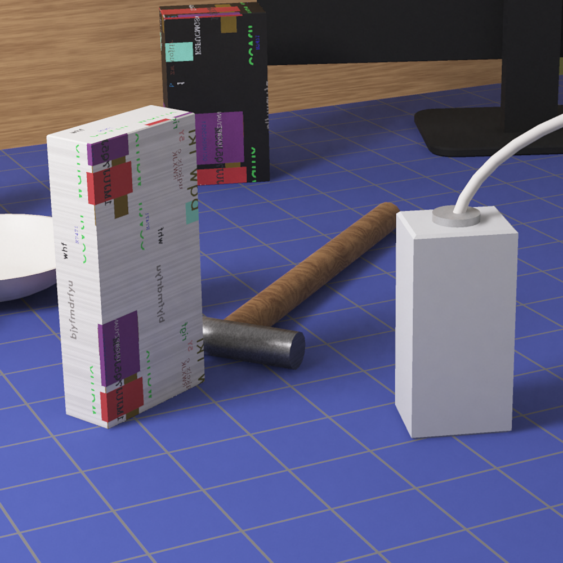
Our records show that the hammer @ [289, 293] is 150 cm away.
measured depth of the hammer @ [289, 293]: 150 cm
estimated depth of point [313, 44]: 207 cm
